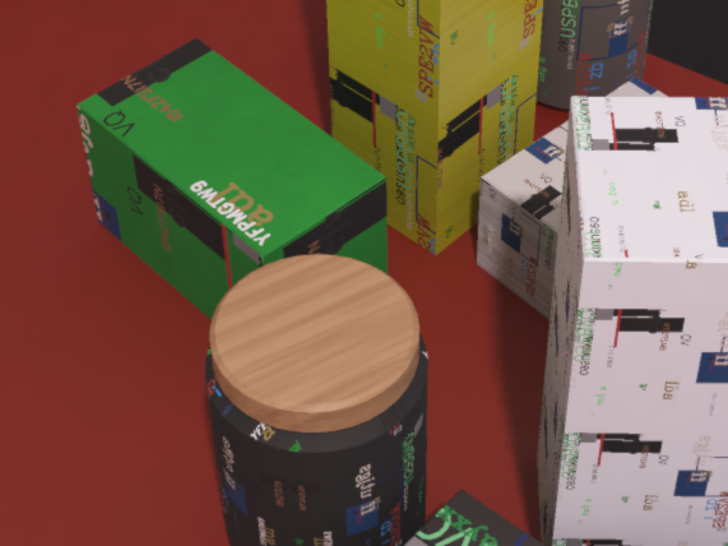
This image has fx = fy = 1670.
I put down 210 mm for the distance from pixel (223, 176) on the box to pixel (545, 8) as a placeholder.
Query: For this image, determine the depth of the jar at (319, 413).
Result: 564 mm
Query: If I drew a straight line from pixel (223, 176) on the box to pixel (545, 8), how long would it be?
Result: 192 mm
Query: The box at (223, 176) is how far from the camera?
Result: 705 mm
